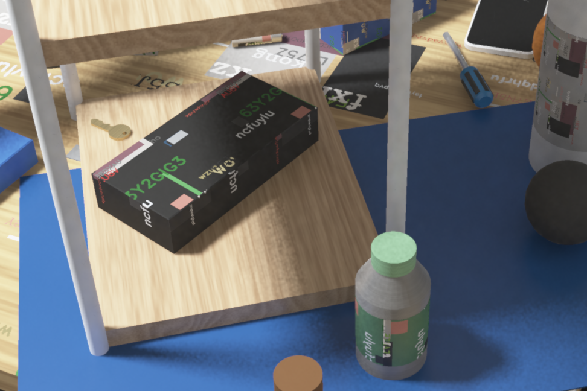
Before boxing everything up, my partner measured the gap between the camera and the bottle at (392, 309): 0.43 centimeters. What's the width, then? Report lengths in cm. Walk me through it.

0.43 centimeters can't be right, so I'll go by the picture.
Distance ≈ 74.7 cm
Opposite edges: (355, 305), (429, 305)
Apparent size = 429 - 355 = 74 px
Focal length ≈ 1100 px
Physical size = distance × apparent size / focal length = 74.7 × 74 / 1100 = 5.0 cm
